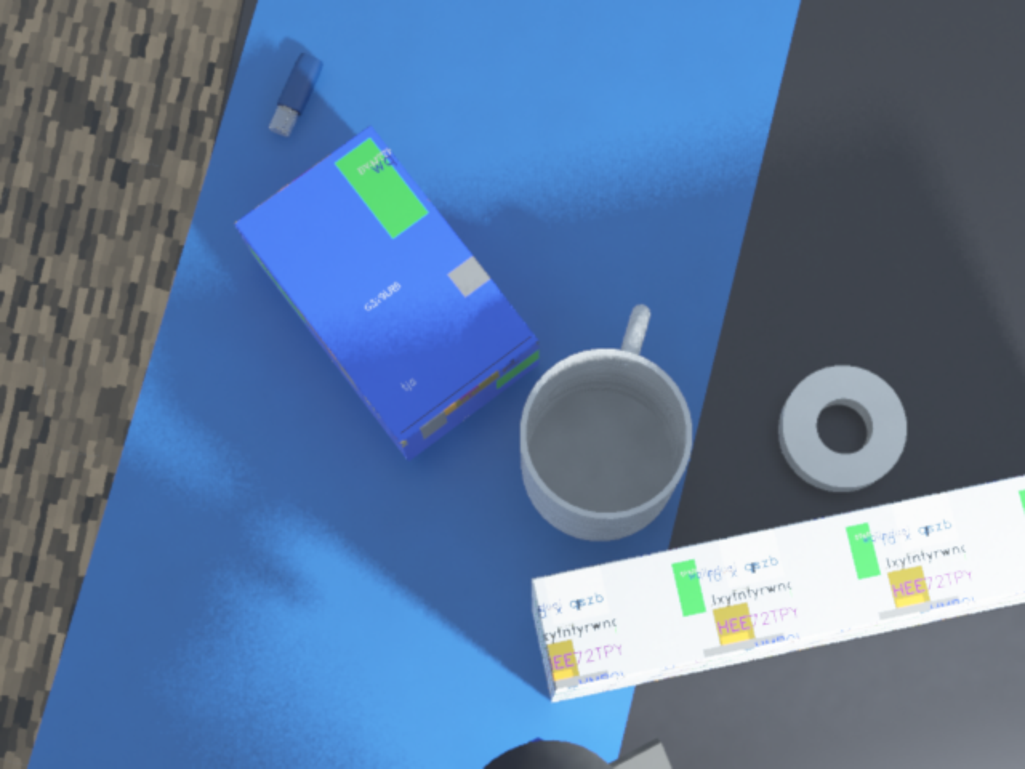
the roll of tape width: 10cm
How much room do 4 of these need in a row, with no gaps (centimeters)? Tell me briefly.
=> That would be 40 cm.
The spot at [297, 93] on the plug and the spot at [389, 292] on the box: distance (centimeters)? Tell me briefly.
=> I get 21.3 cm.
